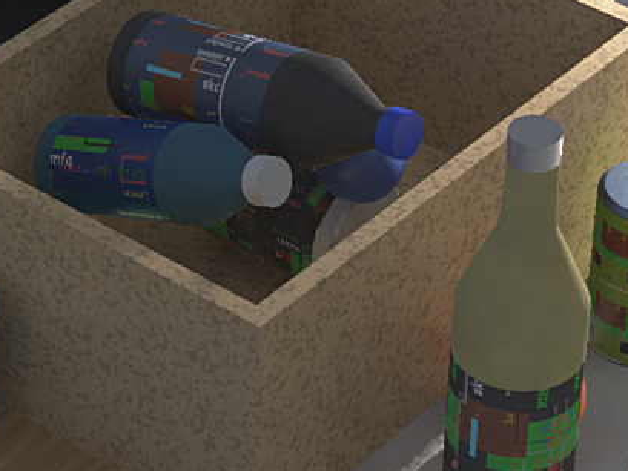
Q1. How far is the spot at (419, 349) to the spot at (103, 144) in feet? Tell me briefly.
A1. Roughly 0.8 feet.

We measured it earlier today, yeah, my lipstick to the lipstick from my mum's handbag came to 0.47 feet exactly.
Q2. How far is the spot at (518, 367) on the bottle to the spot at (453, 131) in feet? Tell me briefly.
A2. It comes to 1.4 feet.

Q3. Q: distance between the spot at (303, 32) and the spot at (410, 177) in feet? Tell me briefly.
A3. approx 0.4 feet

